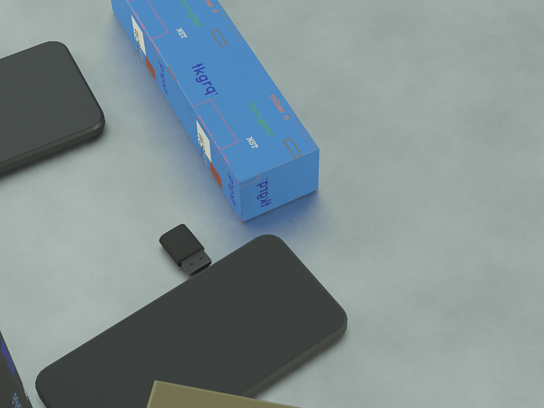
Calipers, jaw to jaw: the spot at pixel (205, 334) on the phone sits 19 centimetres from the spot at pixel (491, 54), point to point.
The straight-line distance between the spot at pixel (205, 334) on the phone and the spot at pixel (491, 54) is 19 centimetres.
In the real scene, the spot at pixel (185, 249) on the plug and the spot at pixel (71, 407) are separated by 8 centimetres, point to point.
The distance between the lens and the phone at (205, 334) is 44 centimetres.
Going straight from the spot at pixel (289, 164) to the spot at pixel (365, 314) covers 7 centimetres.
